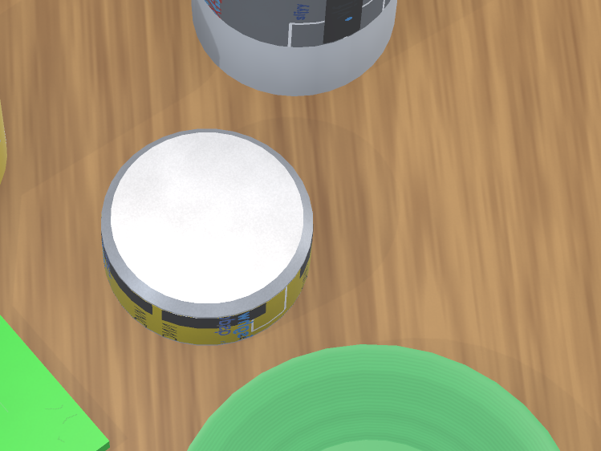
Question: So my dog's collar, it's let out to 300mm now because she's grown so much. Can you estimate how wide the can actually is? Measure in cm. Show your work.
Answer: Distance from the camera: about 101.4 cm
Edges: (101, 237), (312, 237)
Apparent span = 312 - 101 = 211 px
Focal length: about 2550 px
Real span = distance from the camera * apparent span / focal length = 101.4 * 211 / 2550 = 8.4 cm
